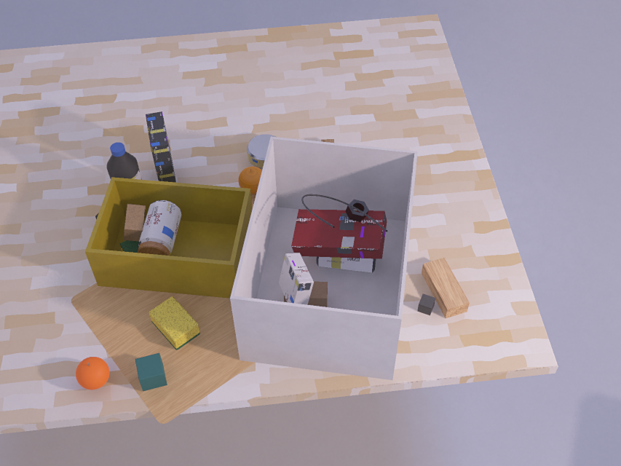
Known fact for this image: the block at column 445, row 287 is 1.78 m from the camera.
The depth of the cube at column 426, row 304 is 1.76 m.
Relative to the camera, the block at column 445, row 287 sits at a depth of 1.78 m.
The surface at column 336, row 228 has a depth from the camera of 1.78 m.
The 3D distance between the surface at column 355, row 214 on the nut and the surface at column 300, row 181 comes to 0.2 m.
